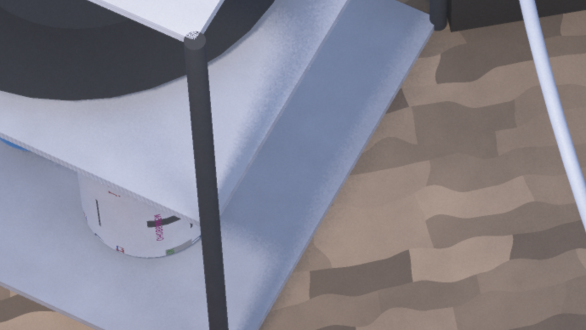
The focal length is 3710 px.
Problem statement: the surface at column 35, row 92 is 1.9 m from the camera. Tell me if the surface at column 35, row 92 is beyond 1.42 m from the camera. Yes
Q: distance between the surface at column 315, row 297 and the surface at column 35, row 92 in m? 0.25
